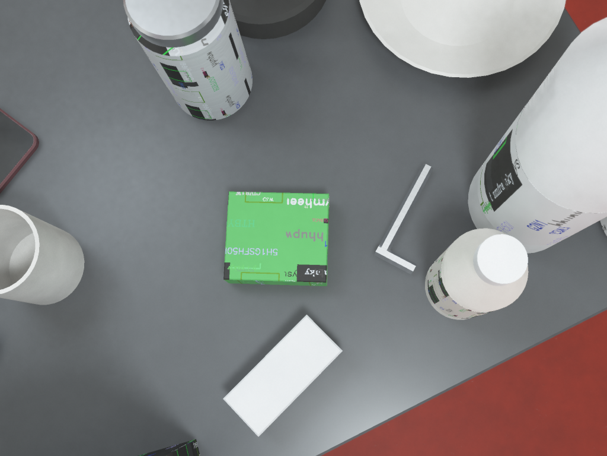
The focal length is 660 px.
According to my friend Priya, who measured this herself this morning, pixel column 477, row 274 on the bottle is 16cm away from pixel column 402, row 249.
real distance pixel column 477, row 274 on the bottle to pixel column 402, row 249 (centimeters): 16
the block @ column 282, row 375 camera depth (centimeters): 55.3
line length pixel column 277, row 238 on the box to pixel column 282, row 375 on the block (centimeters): 11.7
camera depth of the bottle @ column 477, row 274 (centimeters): 44.9
